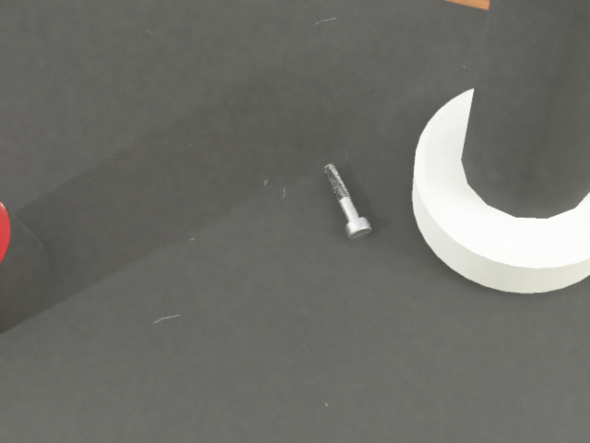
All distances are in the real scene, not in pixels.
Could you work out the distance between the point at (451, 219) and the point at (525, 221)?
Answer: 3 centimeters.
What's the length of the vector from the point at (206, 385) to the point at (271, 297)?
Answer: 4.9 centimeters.
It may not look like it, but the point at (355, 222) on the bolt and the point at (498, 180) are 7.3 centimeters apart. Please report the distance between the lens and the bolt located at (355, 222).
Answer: 31.2 centimeters.
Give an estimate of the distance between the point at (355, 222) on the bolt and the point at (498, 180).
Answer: 7.3 centimeters.
